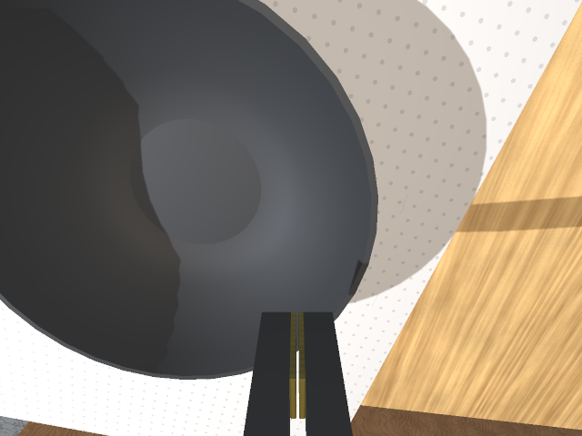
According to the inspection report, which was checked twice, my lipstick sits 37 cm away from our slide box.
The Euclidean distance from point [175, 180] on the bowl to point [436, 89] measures 15.8 cm.
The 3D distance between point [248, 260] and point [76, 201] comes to 10.6 cm.
